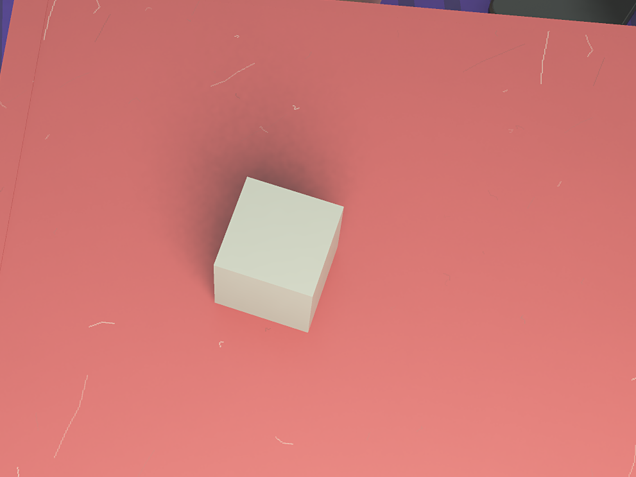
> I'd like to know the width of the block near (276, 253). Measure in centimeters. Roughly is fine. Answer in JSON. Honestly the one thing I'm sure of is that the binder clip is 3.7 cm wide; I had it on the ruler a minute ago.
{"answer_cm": 3}
